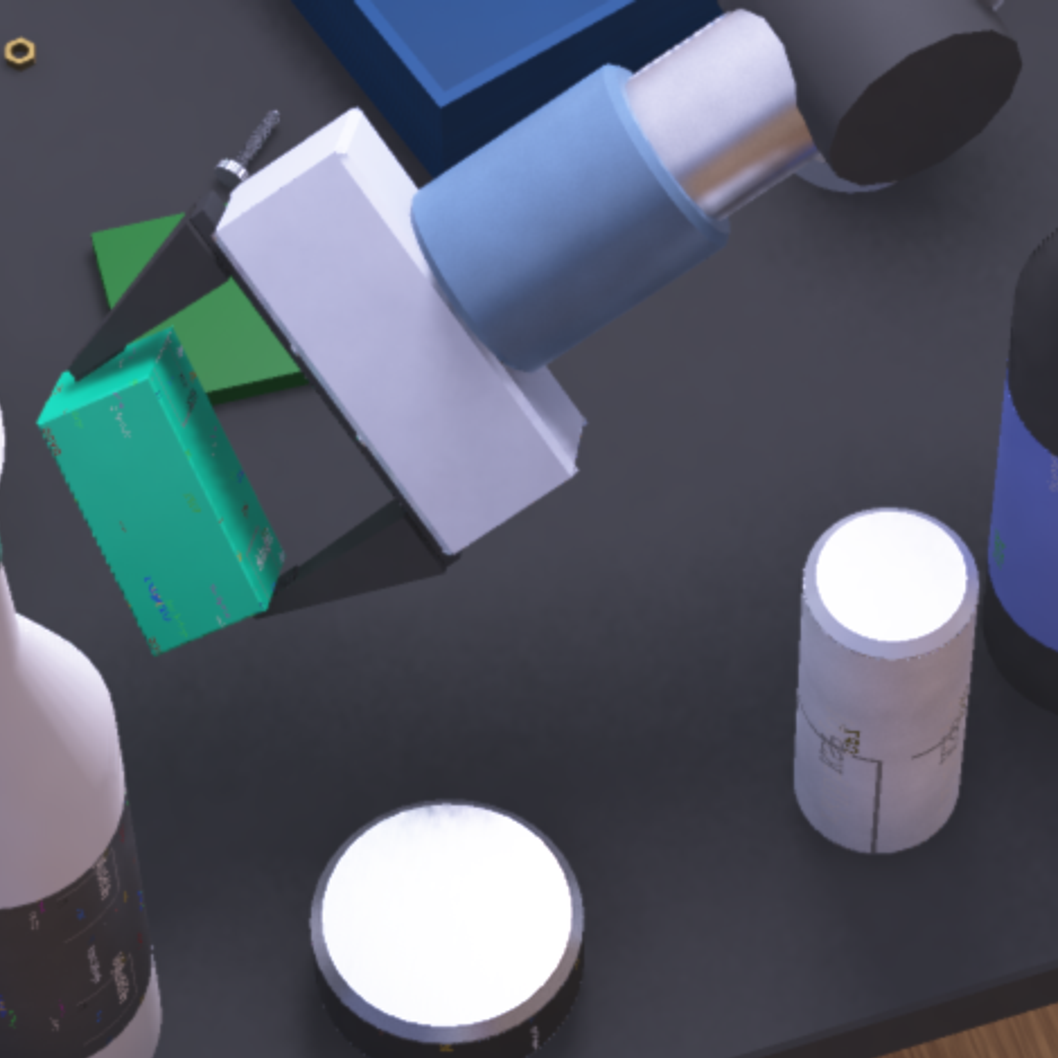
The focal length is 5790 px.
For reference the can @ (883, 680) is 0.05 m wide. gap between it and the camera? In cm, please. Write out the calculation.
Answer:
Real size ≈ 5.0 cm, as given
Edges: (799, 674), (968, 687)
Size in pixels = sqrt((968 - 799)^2 + (687 - 674)^2) = 169 px
Distance = focal length * real size / size in pixels = 5790 * 5.0 / 169 = 171.3 cm
